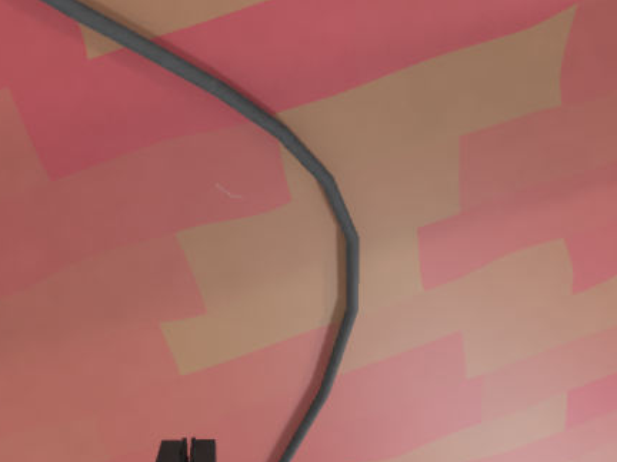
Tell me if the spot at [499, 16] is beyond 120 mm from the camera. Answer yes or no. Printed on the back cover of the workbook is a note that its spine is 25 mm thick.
Yes

